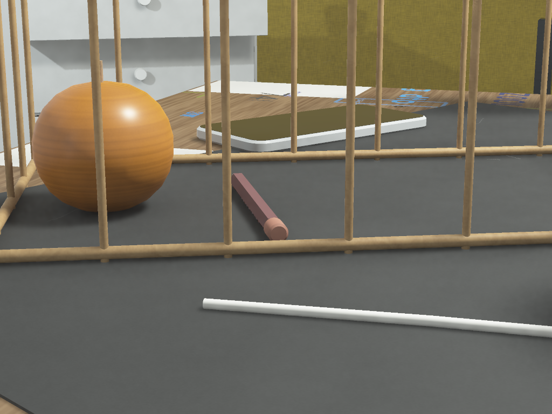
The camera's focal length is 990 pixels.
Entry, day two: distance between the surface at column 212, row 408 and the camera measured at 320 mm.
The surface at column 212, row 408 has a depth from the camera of 320 mm.
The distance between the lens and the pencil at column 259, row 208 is 527 mm.
